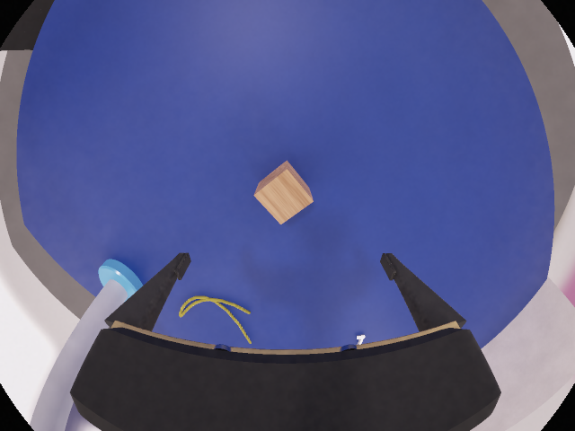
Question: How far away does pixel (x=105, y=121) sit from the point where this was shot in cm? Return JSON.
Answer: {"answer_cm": 14.9}

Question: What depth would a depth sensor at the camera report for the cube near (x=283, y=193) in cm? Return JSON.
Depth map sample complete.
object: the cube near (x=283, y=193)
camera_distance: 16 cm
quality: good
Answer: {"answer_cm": 16}

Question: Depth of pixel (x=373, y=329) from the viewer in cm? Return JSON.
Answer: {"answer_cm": 31}

